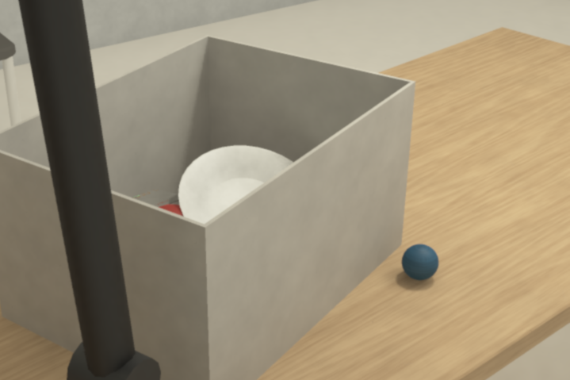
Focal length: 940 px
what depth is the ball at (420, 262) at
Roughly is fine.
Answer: approx. 109 centimeters
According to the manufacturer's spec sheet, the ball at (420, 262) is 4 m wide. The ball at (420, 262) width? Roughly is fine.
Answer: Roughly 4 centimeters. The 4 m figure must have the wrong number or unit.
